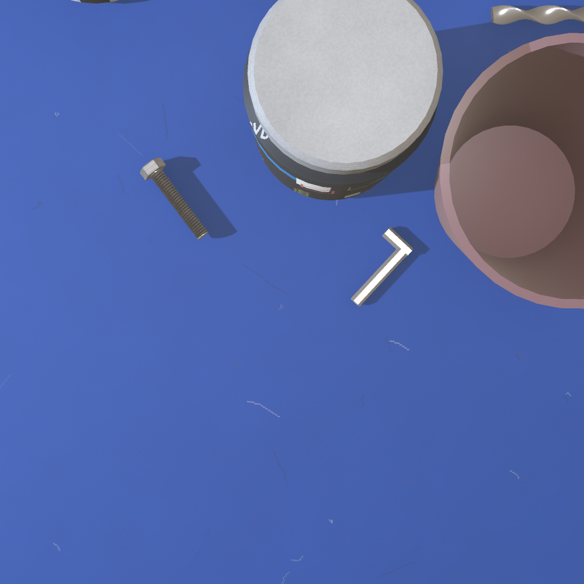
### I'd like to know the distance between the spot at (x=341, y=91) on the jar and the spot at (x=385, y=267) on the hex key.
4.3 inches

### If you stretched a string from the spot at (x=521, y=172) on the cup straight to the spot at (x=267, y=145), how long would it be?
5 inches

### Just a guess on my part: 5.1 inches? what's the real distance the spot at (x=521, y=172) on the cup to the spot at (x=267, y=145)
5 inches

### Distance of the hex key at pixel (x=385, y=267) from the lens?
12.5 inches

